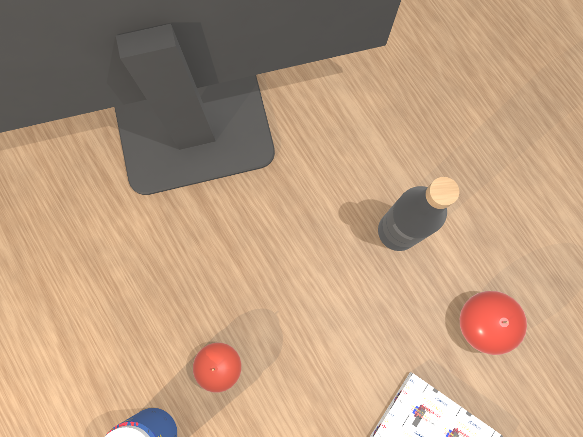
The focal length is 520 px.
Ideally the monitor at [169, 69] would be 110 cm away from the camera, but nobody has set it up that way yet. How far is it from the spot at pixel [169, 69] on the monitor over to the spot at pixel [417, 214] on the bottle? 31.2 cm
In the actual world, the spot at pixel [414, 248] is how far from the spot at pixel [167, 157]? 38.5 cm
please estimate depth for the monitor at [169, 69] 54.2 cm
